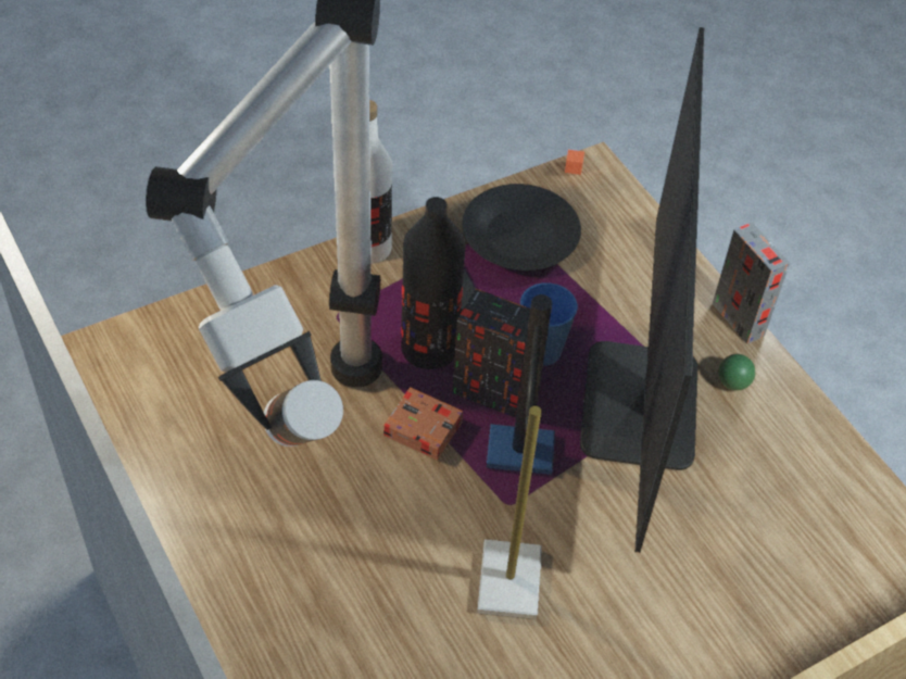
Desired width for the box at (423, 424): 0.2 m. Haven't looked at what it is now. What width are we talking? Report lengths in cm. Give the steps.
Distance from the camera: about 196.8 cm
Edge pixels: (394, 410), (451, 436)
Size in the image = sqrt((451 - 394)^2 + (436 - 410)^2) = 63 px
Focal length: about 1360 px
Physical size = distance from the camera * size in the image / focal length = 196.8 * 63 / 1360 = 9.1 cm
